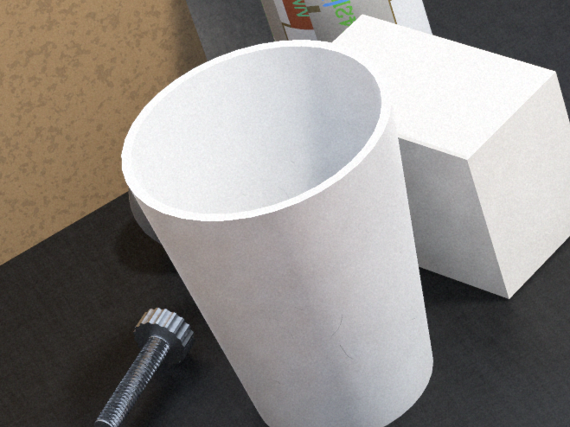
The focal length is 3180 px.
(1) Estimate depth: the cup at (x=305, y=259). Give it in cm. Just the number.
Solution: 94.2
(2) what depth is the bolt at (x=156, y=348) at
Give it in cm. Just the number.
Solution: 104
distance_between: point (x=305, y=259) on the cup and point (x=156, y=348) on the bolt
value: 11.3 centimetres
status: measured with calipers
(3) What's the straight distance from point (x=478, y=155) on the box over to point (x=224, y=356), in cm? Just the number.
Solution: 11.5
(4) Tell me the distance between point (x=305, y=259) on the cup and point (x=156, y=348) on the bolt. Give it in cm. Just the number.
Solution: 11.3
